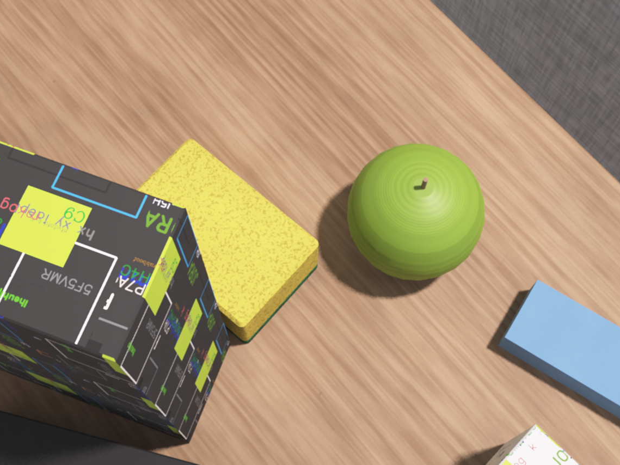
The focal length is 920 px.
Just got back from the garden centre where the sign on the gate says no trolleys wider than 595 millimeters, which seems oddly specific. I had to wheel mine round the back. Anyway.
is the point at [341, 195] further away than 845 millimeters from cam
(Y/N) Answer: N
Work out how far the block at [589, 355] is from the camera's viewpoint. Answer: Roughly 495 millimeters
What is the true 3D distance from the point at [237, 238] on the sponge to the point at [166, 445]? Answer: Roughly 118 millimeters
